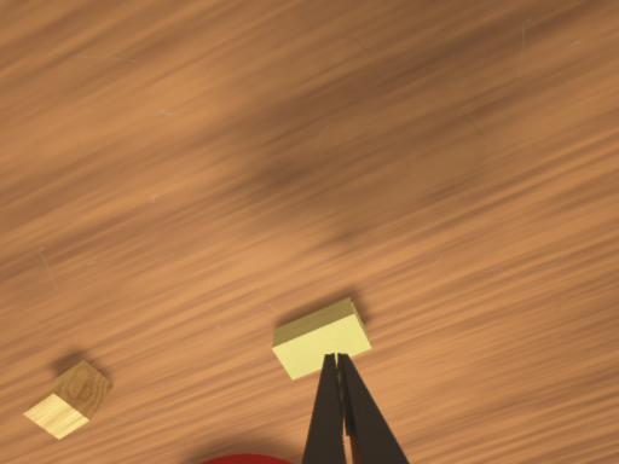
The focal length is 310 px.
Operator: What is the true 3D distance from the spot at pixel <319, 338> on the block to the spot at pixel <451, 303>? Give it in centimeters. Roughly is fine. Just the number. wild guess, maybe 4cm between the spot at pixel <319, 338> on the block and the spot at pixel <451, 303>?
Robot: 8
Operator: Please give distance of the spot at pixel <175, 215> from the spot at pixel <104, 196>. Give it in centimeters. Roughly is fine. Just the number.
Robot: 3
